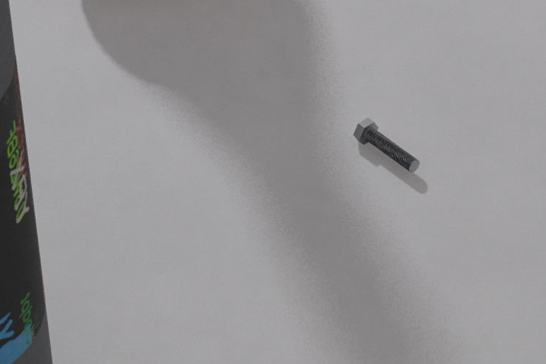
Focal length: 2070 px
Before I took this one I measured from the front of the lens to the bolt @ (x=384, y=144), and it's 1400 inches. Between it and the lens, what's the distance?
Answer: I think there's been a mix-up: it looks like 32.7 inches, not 1400 inches.
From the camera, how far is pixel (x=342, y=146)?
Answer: Roughly 33.1 inches from the viewpoint.
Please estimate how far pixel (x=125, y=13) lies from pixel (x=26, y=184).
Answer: It's about 9.5 inches.
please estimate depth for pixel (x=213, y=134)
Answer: 33.3 inches from the camera.
